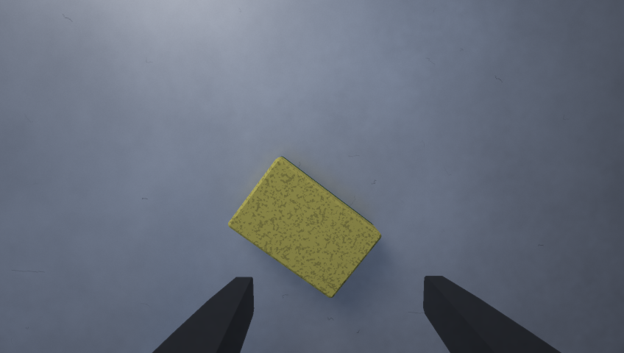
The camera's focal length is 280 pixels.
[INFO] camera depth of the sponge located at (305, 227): 20 cm.
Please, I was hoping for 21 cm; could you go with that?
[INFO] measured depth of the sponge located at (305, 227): 20 cm.
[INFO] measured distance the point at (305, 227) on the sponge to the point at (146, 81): 16 cm.
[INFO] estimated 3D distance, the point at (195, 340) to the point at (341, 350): 21 cm.
